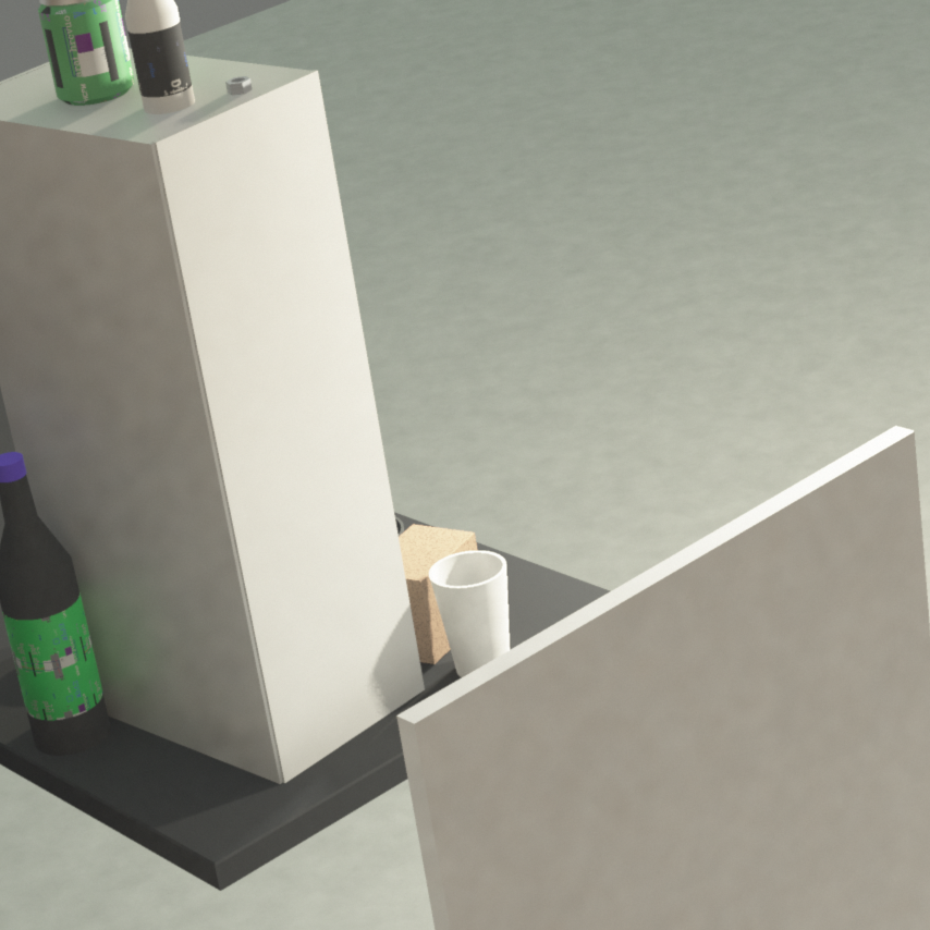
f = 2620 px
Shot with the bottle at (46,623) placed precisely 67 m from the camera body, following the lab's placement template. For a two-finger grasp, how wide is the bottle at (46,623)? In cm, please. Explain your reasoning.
67 m can't be right, so I'll go by the picture.
Distance from the camera ≈ 248.7 cm
Edges: (2, 612), (79, 594)
Size in the image = √((79 − 2)² + (612 − 594)²) = 79 px
Real size = distance from the camera × size in the image ÷ focal length = 248.7 × 79 ÷ 2620 = 7.5 cm
